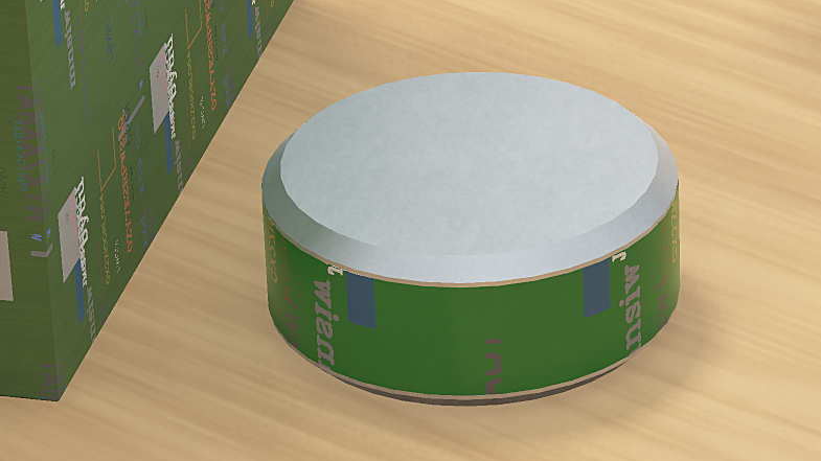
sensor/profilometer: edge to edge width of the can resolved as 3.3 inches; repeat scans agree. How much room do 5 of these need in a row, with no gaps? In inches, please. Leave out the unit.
16.5

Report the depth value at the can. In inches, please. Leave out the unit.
40.3

